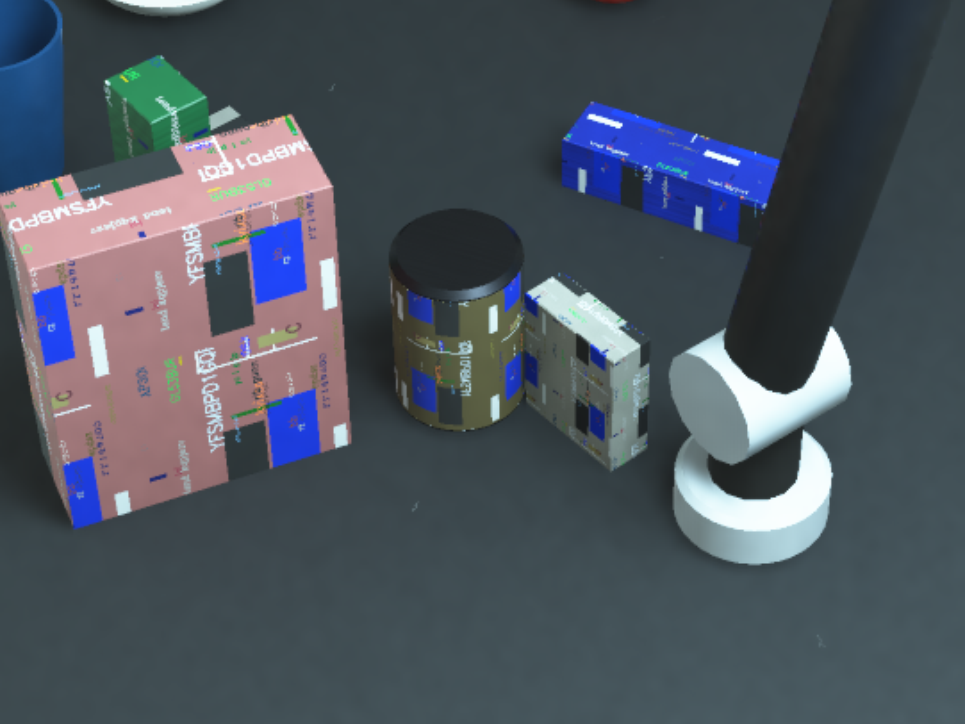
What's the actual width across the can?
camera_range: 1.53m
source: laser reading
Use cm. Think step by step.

Distance from the camera = 153.0 cm (given)
Opposite edges: (394, 321), (524, 319)
Apparent size = √((524 − 394)² + (321 − 319)²) = 130 px
Focal length ≈ 2790 px
Real size = distance from the camera × apparent size ÷ focal length = 153.0 × 130 ÷ 2790 = 7.1 cm
